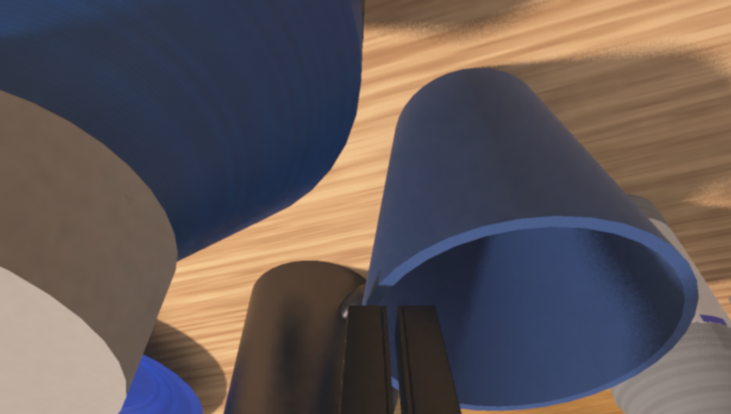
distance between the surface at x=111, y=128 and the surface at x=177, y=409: 329 millimetres
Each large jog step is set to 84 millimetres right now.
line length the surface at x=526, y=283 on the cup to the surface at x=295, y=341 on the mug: 98 millimetres
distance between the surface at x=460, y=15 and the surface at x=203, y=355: 247 millimetres
